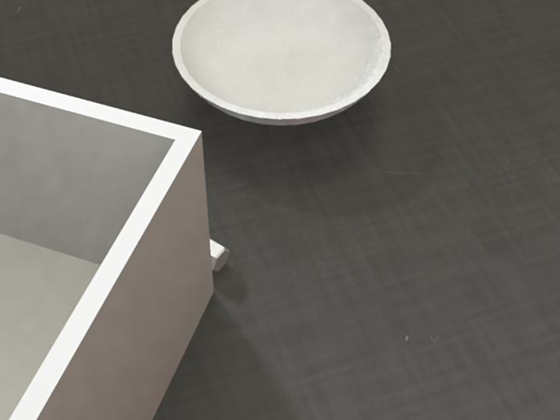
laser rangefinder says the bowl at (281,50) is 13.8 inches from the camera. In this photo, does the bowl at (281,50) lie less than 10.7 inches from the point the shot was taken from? no
